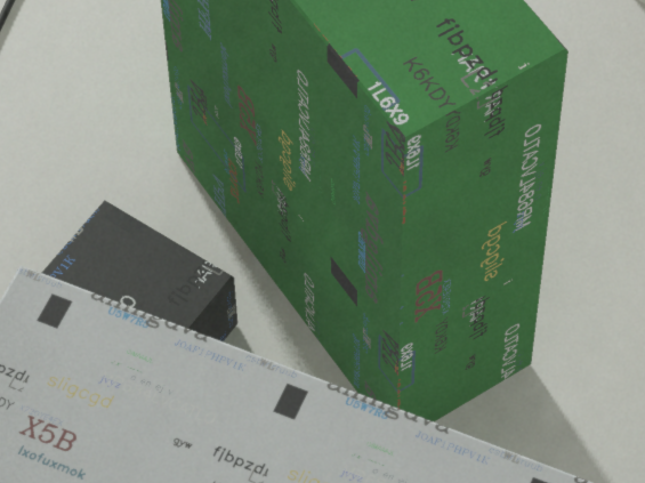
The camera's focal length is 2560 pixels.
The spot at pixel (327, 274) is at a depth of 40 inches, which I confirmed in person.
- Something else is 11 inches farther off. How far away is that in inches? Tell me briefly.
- It works out to 51 inches.
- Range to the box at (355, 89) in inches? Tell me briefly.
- 34.5 inches.
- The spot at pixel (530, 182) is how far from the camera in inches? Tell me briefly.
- That's 36.9 inches.
